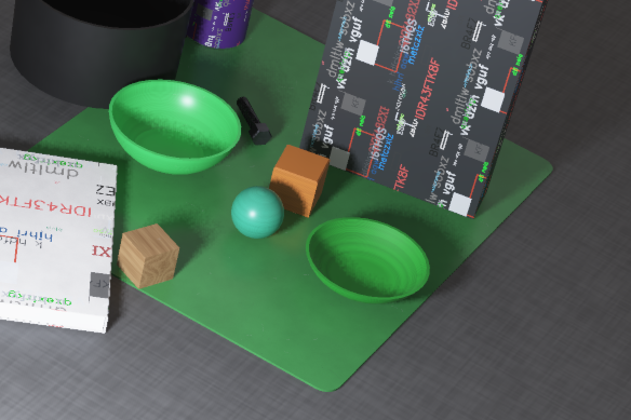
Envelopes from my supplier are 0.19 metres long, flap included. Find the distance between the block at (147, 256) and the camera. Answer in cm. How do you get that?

Actual size ≈ 5.8 cm
Opposite edges: (117, 265), (177, 247)
Size in pixels = sqrt((177 - 117)^2 + (265 - 247)^2) = 63 px
Focal length ≈ 2340 px
Depth = focal length * actual size / size in pixels = 2340 * 5.8 / 63 = 215.4 cm
